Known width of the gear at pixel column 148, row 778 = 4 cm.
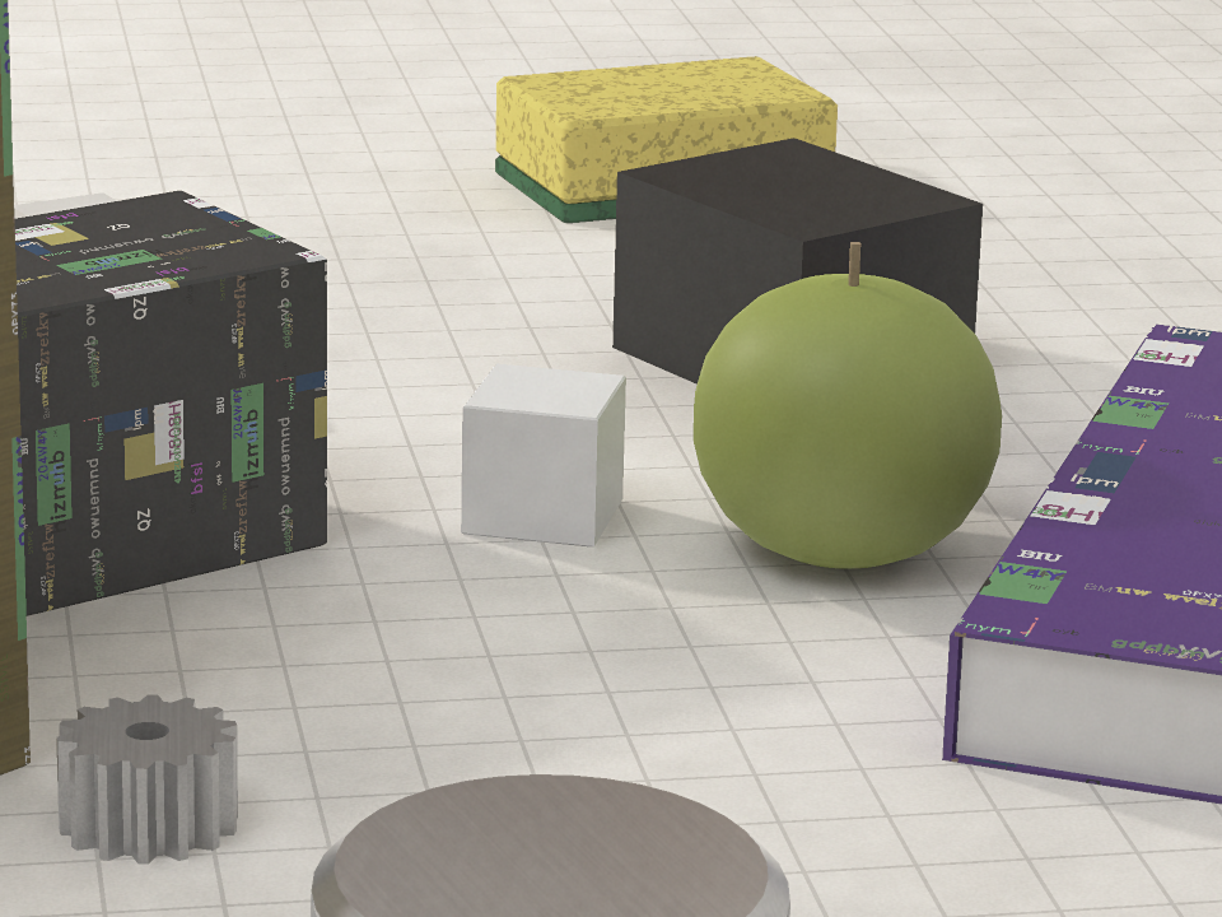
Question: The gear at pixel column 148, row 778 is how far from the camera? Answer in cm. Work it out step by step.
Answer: Physical size = 4.0 cm, as given
Edges: (57, 781), (237, 776)
Size in pixels = sqrt((237 - 57)^2 + (781 - 776)^2) = 180 px
Focal length ≈ 3880 px
Depth = focal length * physical size / size in pixels = 3880 * 4.0 / 180 = 86.2 cm
